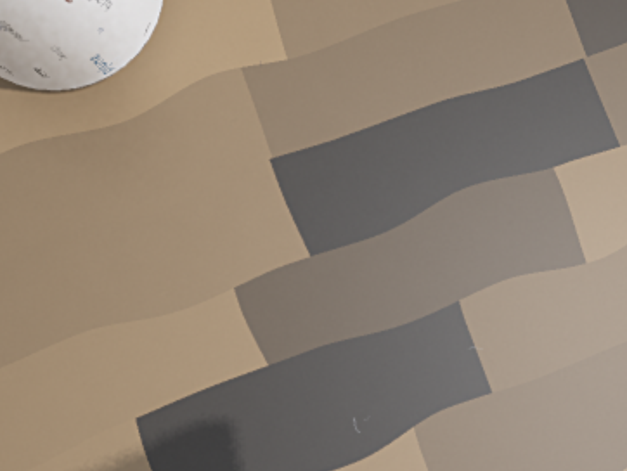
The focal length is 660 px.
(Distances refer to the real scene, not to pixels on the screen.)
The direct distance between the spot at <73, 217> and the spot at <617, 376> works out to 7 inches.
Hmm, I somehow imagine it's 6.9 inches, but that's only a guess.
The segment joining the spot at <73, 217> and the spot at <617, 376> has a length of 7 inches.
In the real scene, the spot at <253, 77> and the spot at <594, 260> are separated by 4.9 inches, point to point.
